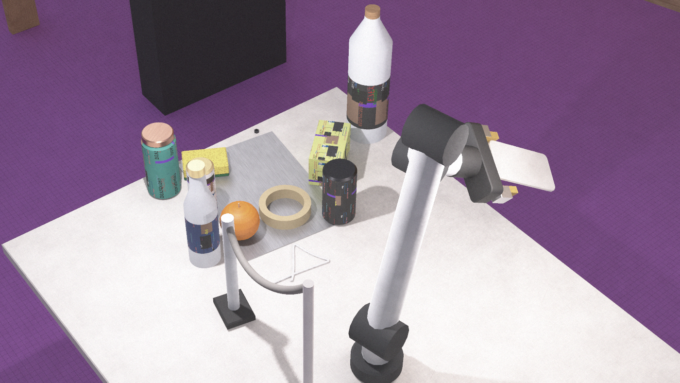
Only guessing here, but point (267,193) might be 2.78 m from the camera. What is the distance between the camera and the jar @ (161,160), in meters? 1.96 m
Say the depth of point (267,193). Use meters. 2.02 m
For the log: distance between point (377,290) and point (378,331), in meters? 0.07 m
